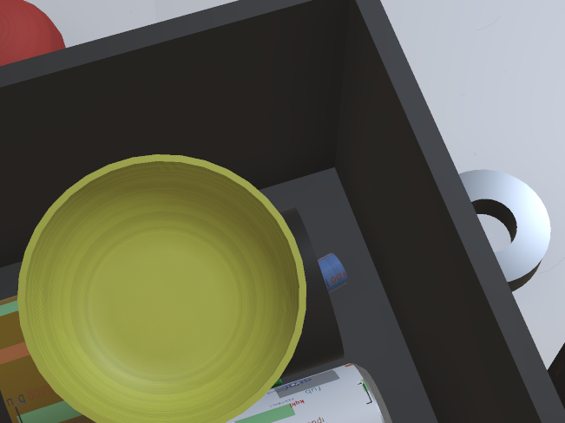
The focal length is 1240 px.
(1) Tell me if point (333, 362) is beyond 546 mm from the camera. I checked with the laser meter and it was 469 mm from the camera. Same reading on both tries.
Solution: No
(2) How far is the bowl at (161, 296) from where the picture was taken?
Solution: 394 mm.
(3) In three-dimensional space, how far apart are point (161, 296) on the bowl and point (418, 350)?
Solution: Straight line: 111 mm.
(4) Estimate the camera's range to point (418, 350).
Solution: Depth: 455 mm.
